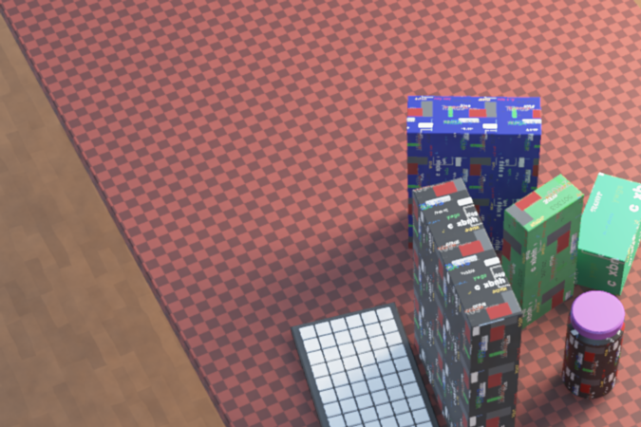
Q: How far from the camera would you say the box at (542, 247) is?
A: 1.97 meters.
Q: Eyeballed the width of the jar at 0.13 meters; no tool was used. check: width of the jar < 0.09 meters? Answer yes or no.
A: Yes.
